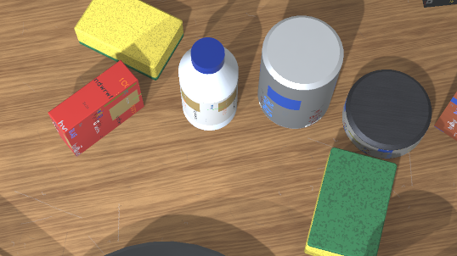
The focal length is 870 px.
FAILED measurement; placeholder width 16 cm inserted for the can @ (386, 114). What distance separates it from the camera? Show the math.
Actual size: about 8.3 cm
Edge pixels: (348, 95), (425, 133)
Size in pixels = sqrt((425 - 348)^2 + (133 - 95)^2) = 86 px
Distance from the camera = focal length * actual size / size in pixels = 870 * 8.3 / 86 = 84.0 cm
